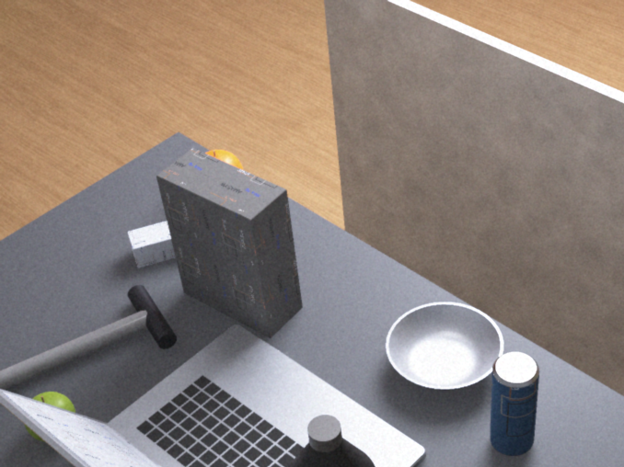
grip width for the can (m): 0.05
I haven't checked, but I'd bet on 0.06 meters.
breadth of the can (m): 0.05
